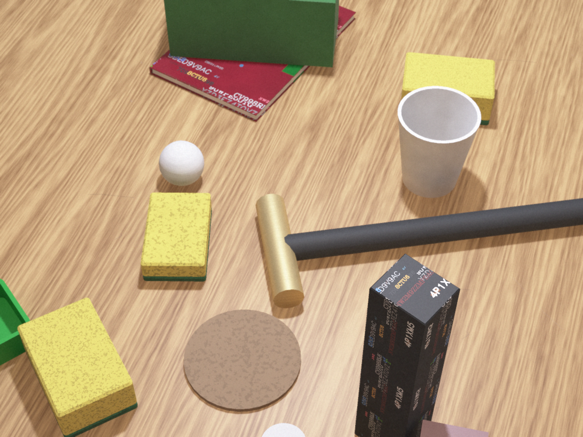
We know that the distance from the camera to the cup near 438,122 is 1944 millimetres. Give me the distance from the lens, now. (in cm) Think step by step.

Depth ~ 194.4 cm (your figure)
There's nothing to calculate: the depth is 194.4 cm.
